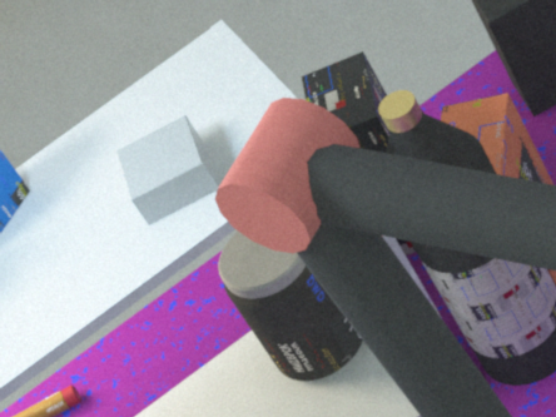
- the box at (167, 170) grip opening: 0.07 m.
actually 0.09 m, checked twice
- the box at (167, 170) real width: 0.09 m.
